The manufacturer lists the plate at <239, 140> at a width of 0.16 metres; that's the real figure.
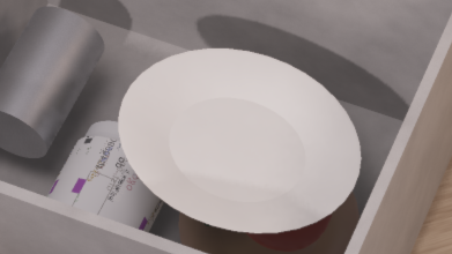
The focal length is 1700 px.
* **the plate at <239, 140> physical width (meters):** 0.16
